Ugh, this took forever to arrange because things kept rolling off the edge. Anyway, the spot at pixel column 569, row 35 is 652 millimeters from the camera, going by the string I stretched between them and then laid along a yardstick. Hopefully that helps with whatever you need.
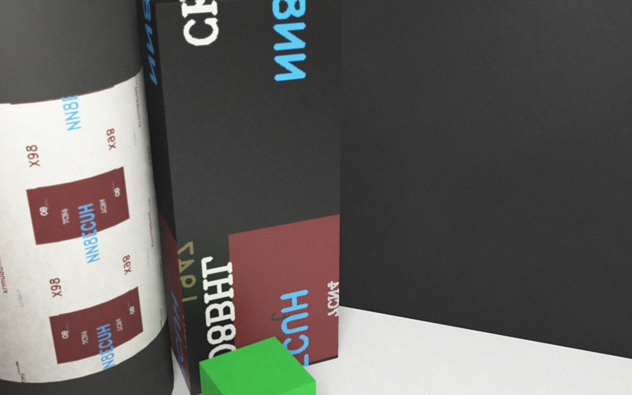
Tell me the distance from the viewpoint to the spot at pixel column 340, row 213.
Approximately 802 millimeters.
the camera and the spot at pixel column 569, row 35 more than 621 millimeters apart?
Yes.
